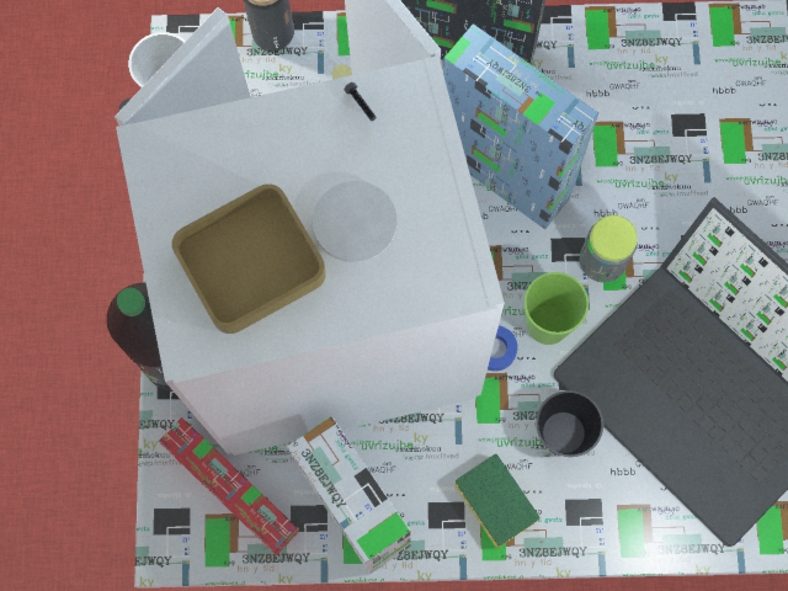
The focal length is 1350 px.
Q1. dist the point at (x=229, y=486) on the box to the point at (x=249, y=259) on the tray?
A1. about 0.48 m

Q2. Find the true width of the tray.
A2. about 0.13 m

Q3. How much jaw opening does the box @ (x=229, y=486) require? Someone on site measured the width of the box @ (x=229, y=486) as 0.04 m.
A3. 0.04 m

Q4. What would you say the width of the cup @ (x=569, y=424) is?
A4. about 0.08 m

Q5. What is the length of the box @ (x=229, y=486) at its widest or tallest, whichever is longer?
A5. about 0.2 m

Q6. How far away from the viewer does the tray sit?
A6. about 1.29 m

